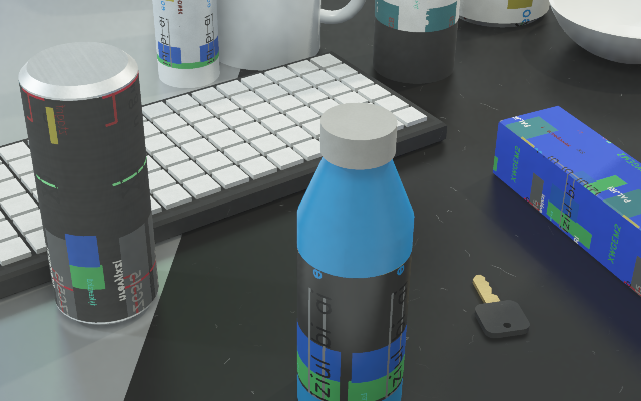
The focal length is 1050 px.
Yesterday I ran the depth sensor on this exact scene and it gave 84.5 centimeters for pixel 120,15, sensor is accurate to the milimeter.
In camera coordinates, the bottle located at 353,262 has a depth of 41.6 centimeters.
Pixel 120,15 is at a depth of 84.5 centimeters.
